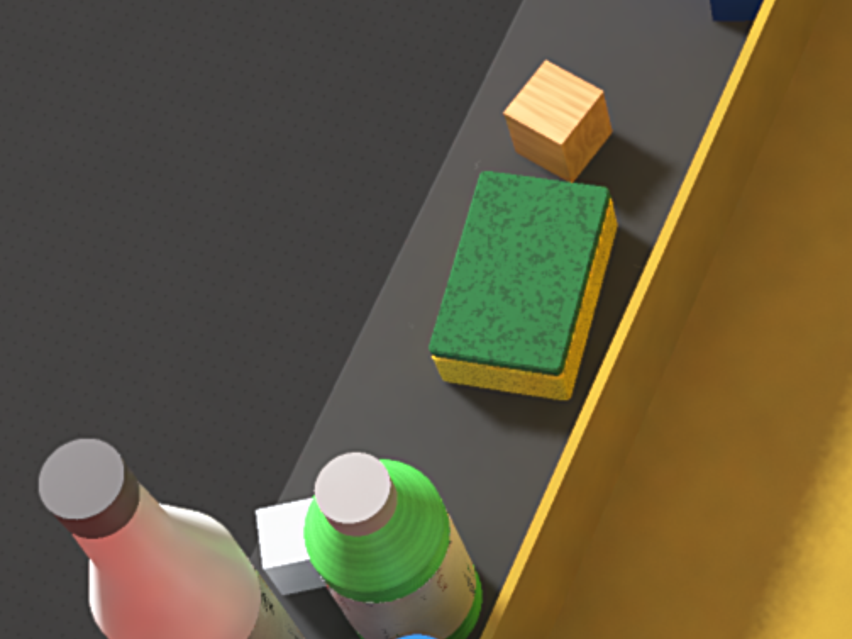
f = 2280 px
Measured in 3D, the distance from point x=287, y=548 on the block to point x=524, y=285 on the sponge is 15.8 cm.
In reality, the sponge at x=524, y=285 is 6.6 cm wide.
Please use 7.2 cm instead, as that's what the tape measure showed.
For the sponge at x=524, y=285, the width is 7.2 cm.
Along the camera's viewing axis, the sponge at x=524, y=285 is 110.2 cm out.
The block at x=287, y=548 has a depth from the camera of 106.7 cm.
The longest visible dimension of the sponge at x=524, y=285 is 10.8 cm.
